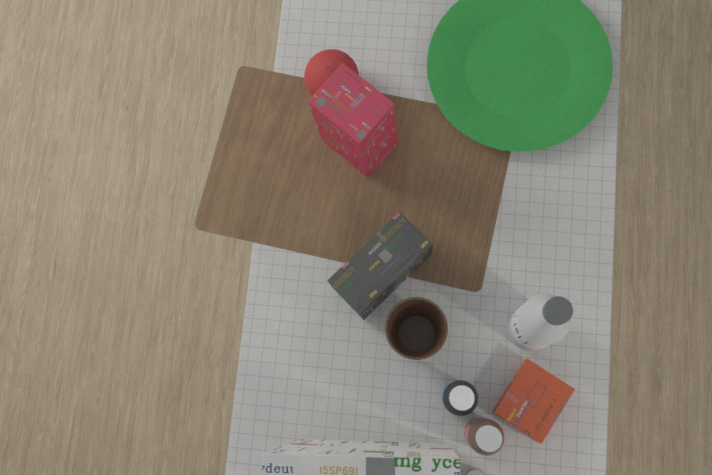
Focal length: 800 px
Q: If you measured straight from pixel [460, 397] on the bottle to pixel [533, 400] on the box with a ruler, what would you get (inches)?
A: around 5.1 inches
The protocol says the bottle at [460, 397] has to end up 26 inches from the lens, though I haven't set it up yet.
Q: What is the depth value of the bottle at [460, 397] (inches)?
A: around 38.2 inches
